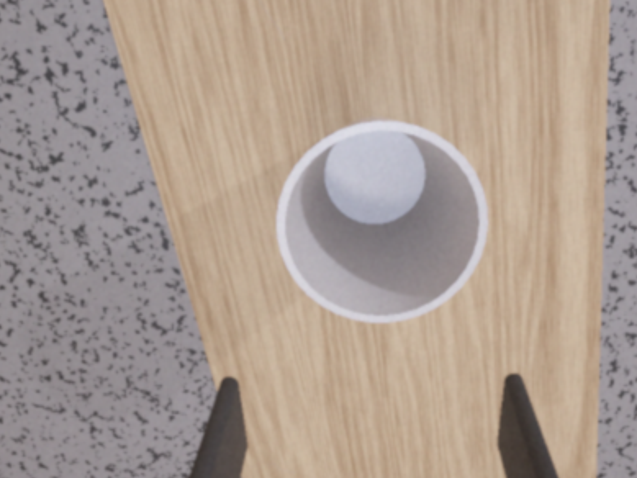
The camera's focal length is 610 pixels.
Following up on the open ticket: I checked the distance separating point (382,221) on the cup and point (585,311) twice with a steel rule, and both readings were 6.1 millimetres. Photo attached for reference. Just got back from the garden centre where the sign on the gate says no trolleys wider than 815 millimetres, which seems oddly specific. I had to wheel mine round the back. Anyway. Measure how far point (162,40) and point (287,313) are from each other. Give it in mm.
Approx. 147 millimetres.
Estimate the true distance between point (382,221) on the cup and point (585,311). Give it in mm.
That 6.1 millimetres doesn't fit this picture. I'd estimate 126 millimetres.
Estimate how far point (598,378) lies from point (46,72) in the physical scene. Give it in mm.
Approx. 330 millimetres.
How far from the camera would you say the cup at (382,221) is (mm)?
Approx. 312 millimetres.
